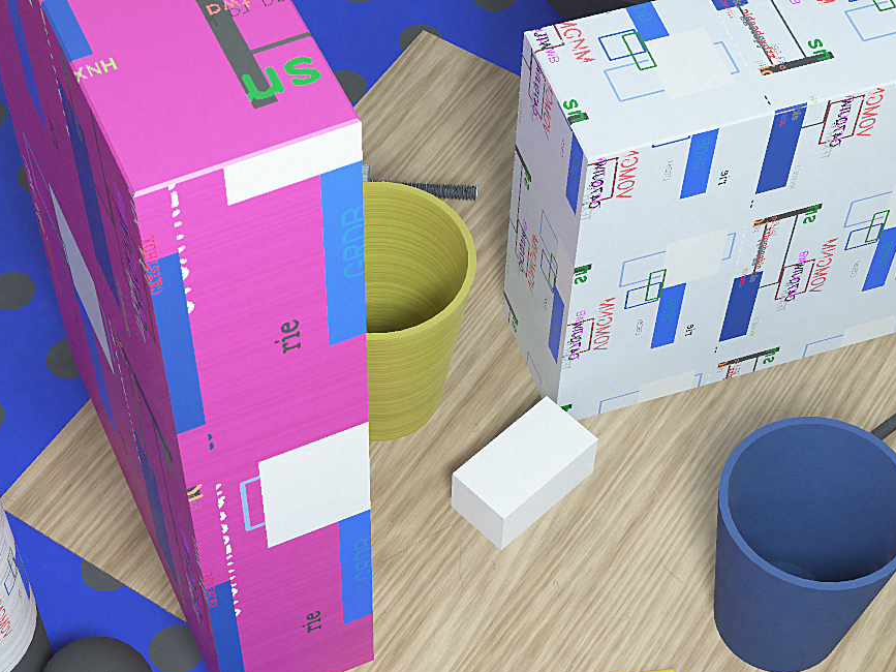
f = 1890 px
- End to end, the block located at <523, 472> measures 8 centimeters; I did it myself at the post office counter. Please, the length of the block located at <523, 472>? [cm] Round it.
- 8 centimeters
